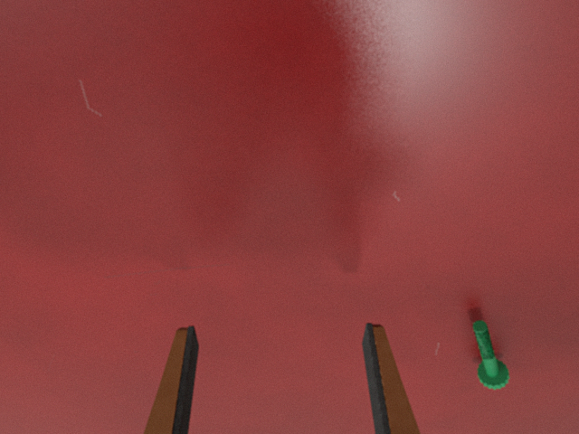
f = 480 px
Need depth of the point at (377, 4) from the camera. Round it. 8 cm
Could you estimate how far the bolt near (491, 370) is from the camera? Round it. 15 cm
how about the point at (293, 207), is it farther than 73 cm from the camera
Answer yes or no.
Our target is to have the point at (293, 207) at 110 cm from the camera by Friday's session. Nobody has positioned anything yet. no
